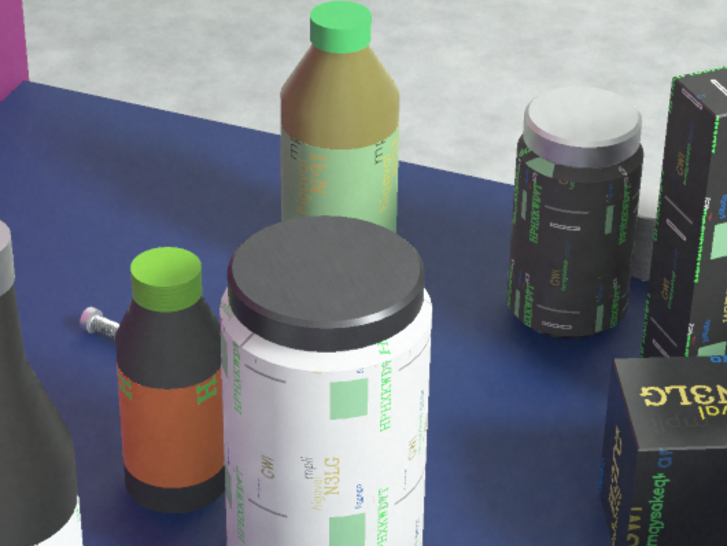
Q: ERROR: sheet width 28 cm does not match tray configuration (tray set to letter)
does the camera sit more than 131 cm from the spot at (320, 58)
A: no
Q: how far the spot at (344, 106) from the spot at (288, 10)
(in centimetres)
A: about 180.4 cm
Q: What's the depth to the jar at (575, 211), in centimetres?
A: about 101.6 cm
